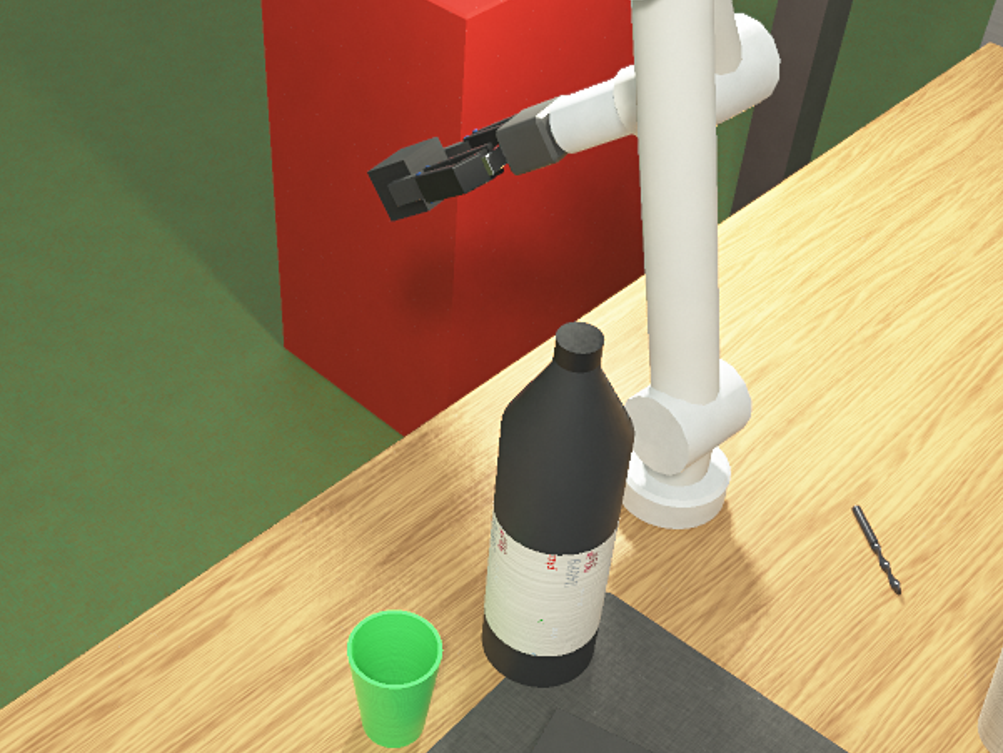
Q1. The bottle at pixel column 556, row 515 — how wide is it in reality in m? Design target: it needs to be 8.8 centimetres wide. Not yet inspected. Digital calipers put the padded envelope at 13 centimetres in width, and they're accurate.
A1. The width across the bottle at pixel column 556, row 515 works out to 0.083 metres.

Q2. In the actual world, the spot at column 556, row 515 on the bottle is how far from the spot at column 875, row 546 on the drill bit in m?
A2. From the spot at column 556, row 515 on the bottle to the spot at column 875, row 546 on the drill bit it is 0.376 metres.

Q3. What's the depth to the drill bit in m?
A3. The z-distance from the camera to the drill bit is 1.119 metres.

